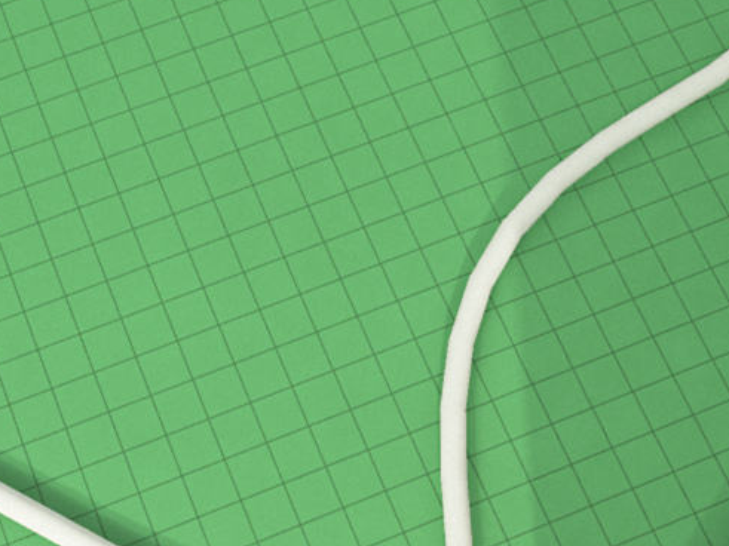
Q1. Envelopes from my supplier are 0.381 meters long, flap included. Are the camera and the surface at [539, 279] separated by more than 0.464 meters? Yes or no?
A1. no

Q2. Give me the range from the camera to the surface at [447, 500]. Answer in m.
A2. 0.332 meters

